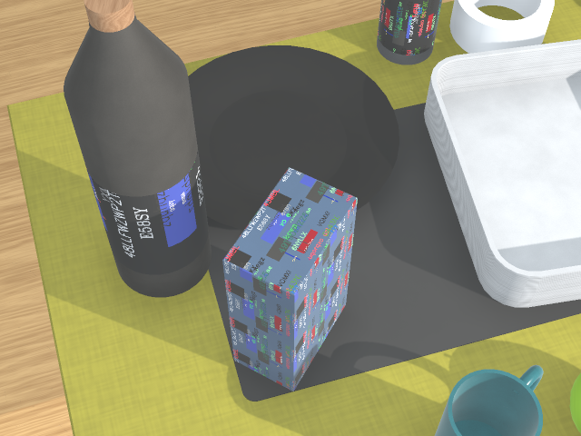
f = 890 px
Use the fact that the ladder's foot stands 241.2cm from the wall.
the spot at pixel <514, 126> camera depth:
90.5cm
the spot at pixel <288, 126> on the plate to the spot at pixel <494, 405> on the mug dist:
35.7cm
